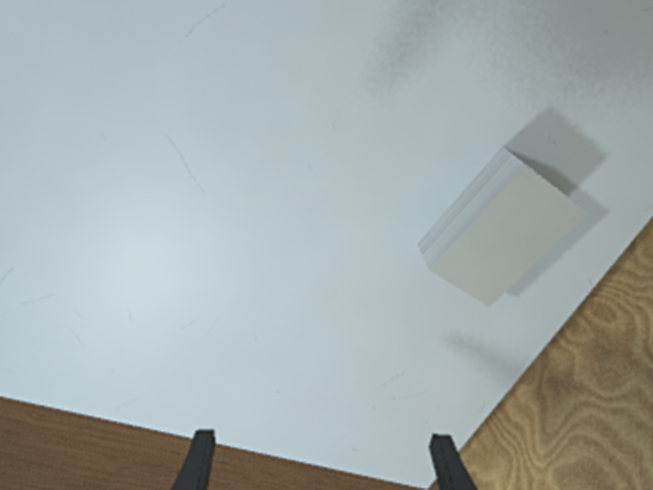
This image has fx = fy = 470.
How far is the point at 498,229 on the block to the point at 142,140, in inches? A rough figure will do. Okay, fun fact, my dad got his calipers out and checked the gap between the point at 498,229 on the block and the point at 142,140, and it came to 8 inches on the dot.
8 inches.
